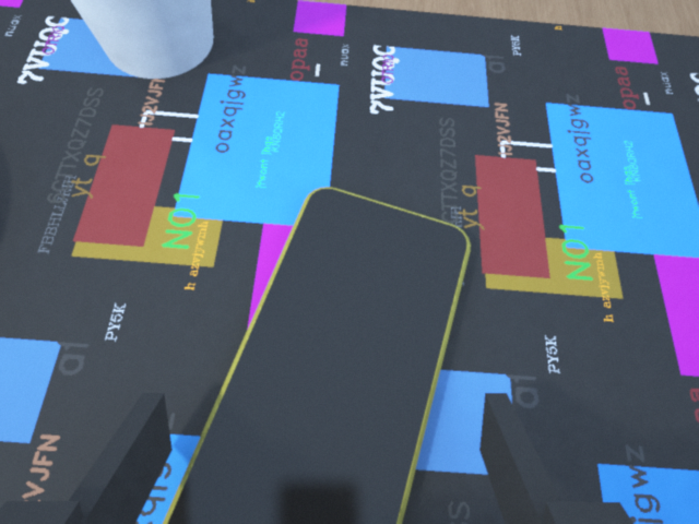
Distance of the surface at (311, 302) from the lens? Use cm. 20.1
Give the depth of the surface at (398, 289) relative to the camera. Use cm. 20.6
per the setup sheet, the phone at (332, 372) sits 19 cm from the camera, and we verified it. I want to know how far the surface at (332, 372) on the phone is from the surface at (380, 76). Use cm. 16.3
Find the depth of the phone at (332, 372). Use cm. 19
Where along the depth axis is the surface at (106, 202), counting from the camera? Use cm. 22.6
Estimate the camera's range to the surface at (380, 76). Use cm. 26.8
